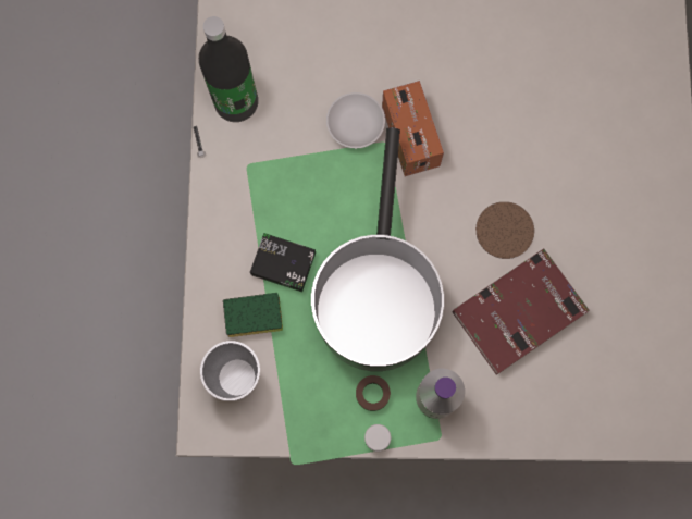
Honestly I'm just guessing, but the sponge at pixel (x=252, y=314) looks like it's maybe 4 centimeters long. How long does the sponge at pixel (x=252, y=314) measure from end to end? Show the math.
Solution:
Depth ≈ 168.9 cm
Edge pixels: (224, 318), (280, 311)
Apparent size = sqrt((280 - 224)^2 + (318 - 311)^2) = 56 px
Focal length ≈ 1070 px
True size = depth * apparent size / focal length = 168.9 * 56 / 1070 = 8.8 cm
